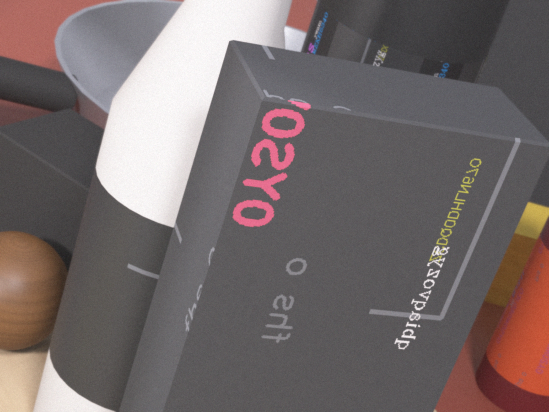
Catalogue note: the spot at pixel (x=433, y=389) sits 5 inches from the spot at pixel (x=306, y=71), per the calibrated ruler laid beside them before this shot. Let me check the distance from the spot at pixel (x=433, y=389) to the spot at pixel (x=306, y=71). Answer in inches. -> 5 inches, as you mentioned.
